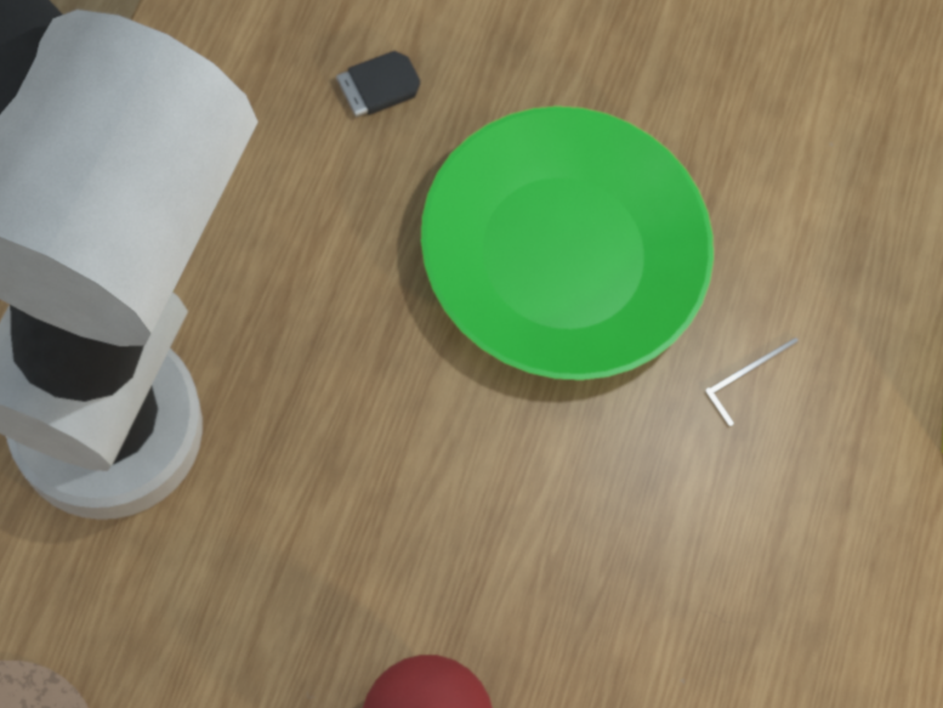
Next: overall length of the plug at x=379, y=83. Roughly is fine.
4 centimeters
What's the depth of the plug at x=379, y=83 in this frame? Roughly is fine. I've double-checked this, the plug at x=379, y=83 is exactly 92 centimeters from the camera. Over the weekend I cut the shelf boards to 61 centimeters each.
92 centimeters
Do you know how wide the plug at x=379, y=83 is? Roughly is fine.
3 centimeters
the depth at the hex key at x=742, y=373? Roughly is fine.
89 centimeters
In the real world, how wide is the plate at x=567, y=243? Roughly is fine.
17 centimeters
